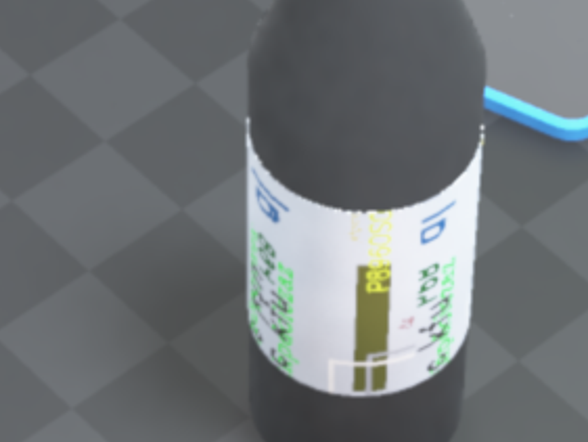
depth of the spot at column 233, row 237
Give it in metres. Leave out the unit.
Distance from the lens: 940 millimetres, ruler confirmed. 0.94
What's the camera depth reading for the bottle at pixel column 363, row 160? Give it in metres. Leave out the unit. 0.796
